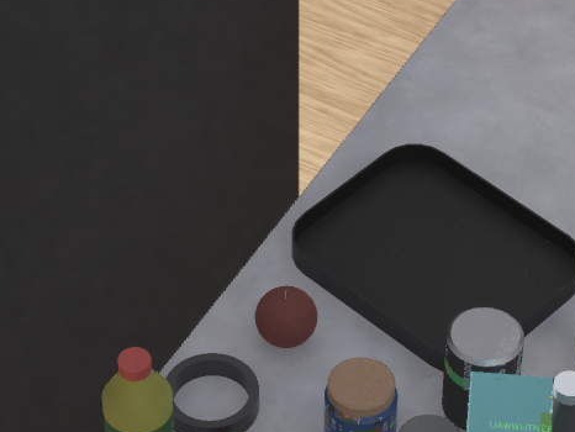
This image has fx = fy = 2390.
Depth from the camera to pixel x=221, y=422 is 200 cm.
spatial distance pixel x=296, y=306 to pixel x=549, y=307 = 23 cm.
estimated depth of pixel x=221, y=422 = 200 cm.
